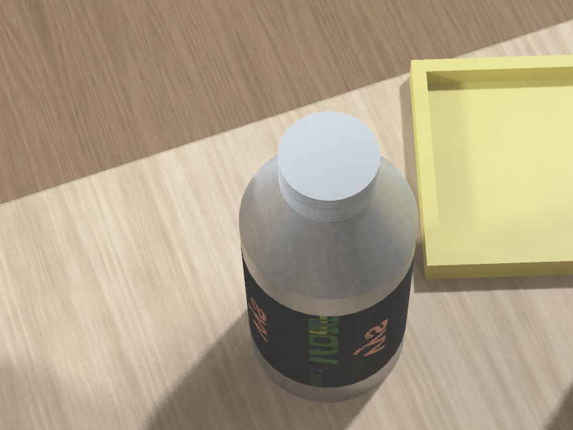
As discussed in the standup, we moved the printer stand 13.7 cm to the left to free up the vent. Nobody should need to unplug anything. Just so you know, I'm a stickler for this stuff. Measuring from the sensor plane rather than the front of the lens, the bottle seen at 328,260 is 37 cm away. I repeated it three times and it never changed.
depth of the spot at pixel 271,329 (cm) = 40.8
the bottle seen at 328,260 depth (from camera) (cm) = 37
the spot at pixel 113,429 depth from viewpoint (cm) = 43.9
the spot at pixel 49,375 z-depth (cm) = 44.7
